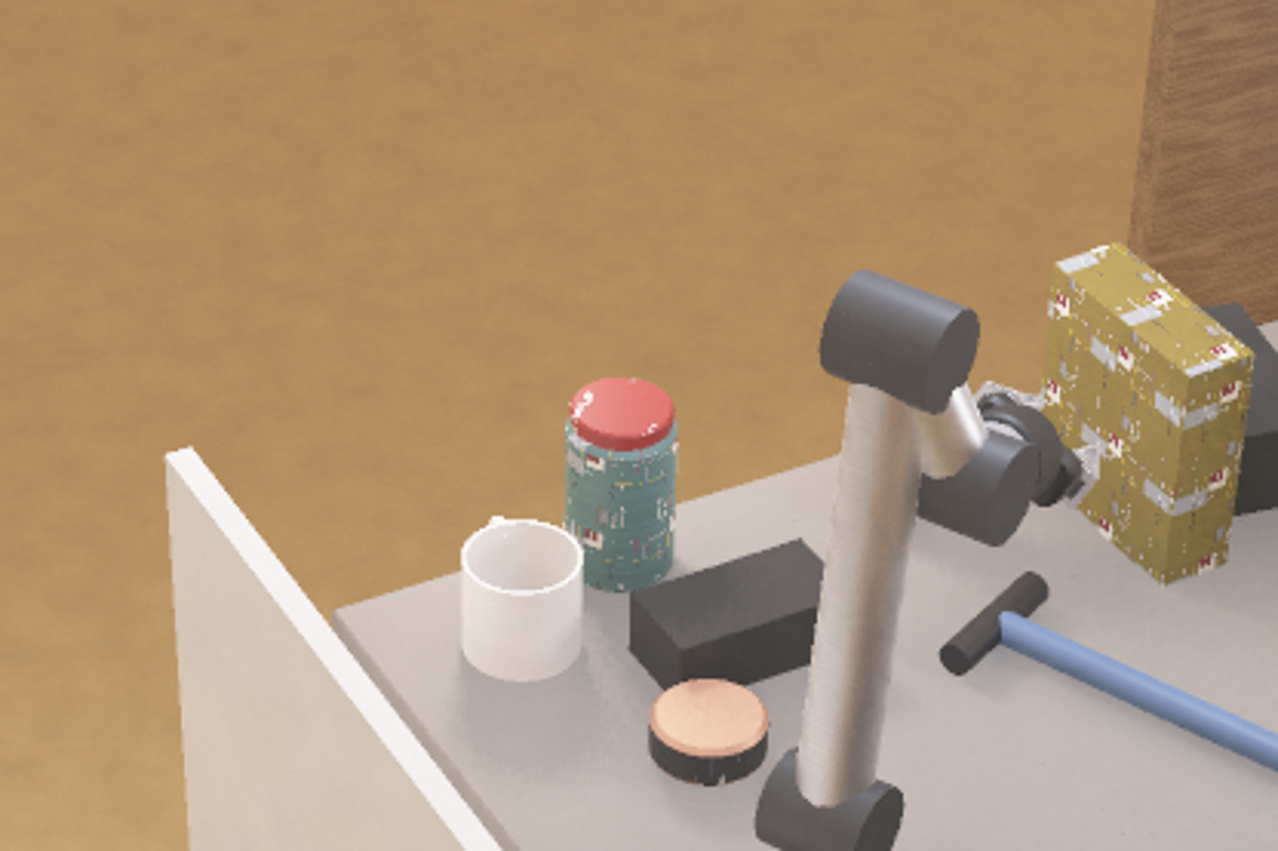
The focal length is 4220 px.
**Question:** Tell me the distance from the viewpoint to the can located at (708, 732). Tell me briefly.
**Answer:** Along the camera's viewing axis, the can located at (708, 732) is 298 cm out.

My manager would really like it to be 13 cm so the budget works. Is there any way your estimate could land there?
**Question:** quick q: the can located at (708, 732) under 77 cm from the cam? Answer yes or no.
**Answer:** no

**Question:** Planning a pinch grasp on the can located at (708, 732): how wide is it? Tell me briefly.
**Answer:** The true width of the can located at (708, 732) is 8 cm.

